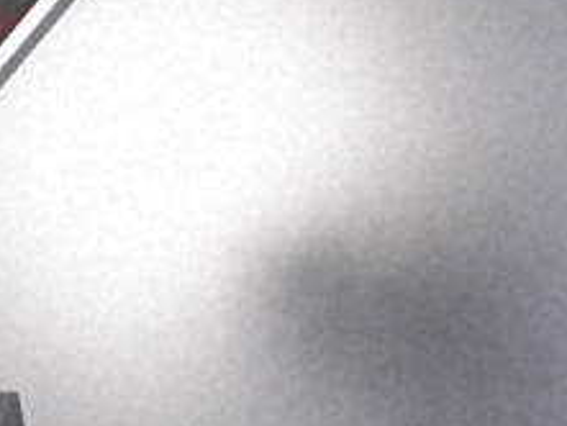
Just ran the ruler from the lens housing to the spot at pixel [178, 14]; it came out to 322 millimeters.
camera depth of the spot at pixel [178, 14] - 322 millimeters
